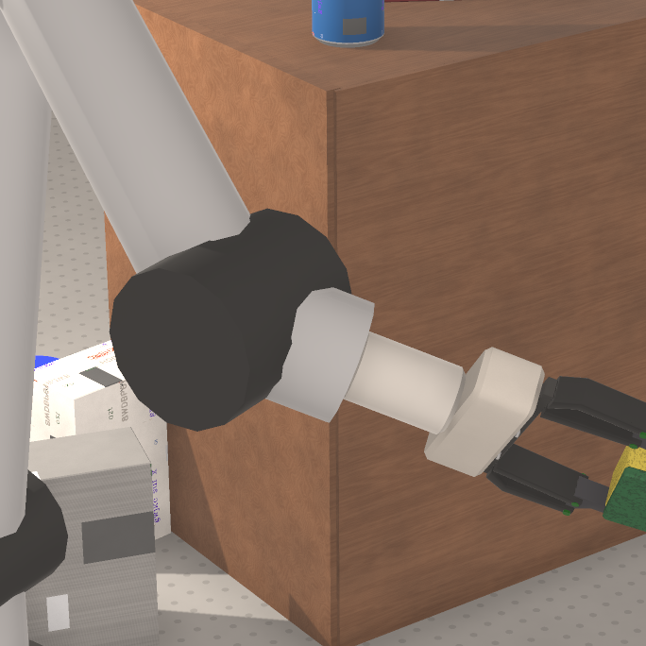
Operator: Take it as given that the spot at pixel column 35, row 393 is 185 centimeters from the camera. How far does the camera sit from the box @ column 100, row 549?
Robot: 172 centimeters
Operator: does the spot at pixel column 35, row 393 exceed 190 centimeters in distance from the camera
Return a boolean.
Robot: False
